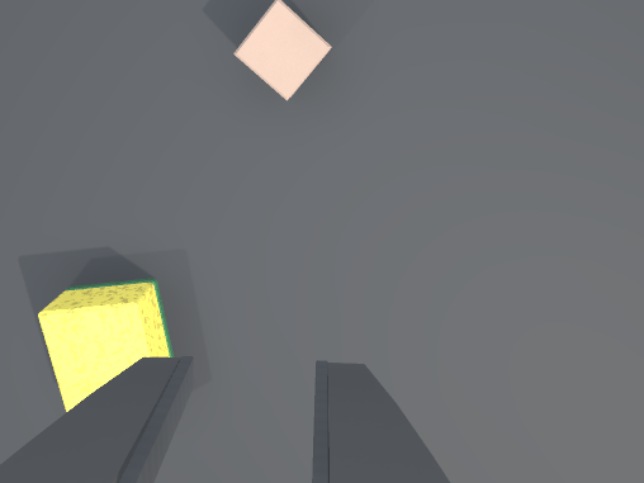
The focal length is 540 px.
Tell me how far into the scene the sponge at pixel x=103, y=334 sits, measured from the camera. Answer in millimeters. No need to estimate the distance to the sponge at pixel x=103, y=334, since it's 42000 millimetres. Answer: Roughly 316 millimetres. The 42000 millimetres figure must have the wrong number or unit.
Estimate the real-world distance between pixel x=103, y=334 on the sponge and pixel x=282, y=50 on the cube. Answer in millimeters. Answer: 189 millimetres
